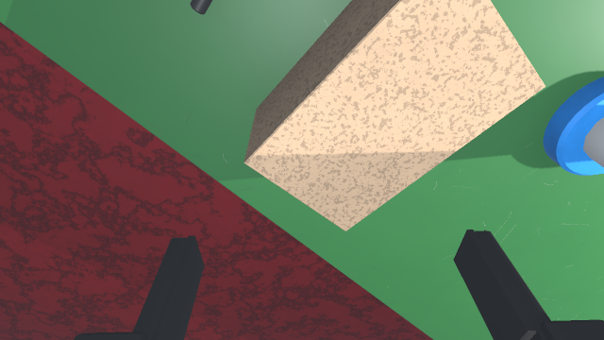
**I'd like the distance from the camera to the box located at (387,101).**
6.6in

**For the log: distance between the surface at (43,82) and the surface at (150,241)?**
25.9in

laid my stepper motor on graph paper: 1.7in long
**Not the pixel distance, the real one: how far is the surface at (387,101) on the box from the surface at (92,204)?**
49.4in

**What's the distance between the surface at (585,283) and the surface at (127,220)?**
50.5in

